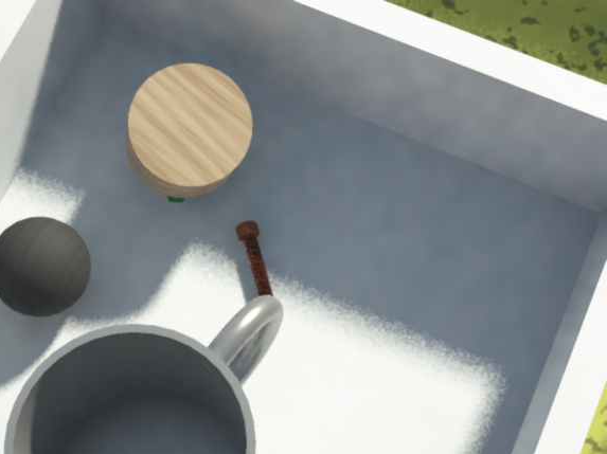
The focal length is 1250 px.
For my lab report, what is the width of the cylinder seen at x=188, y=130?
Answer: 4.8 cm
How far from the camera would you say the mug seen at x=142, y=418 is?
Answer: 48.9 cm
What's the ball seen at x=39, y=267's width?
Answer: 3.9 cm
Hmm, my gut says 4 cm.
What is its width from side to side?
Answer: 3.9 cm
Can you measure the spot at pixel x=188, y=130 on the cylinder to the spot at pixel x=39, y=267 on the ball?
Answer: 7.7 cm
